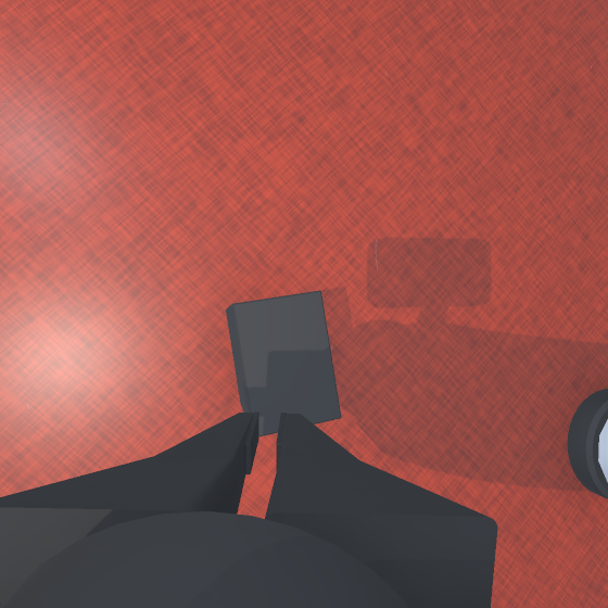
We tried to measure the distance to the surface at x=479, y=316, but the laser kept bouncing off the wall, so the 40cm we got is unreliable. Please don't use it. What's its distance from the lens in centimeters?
It's about 32.3cm away.
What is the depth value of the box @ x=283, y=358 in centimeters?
Depth: 20cm.
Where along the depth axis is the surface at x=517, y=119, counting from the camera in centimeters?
Around 34cm.
